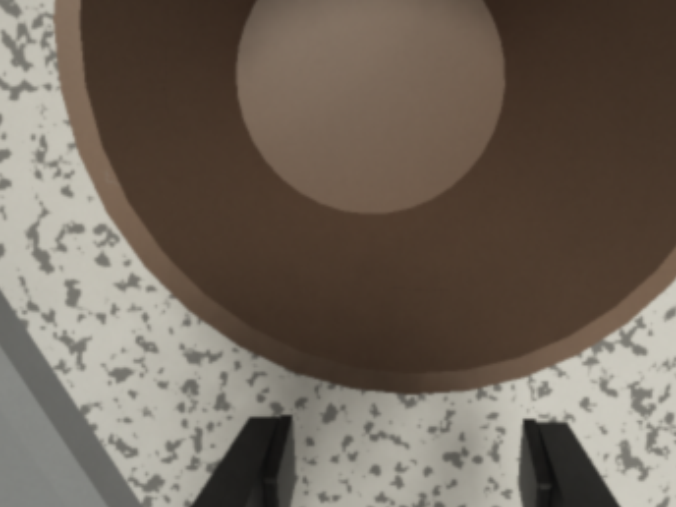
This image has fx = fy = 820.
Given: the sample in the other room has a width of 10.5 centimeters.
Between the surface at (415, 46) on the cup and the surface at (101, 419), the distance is 11 centimeters.
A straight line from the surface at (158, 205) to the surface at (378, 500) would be 11.3 centimeters long.
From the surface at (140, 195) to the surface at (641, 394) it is 14 centimeters.
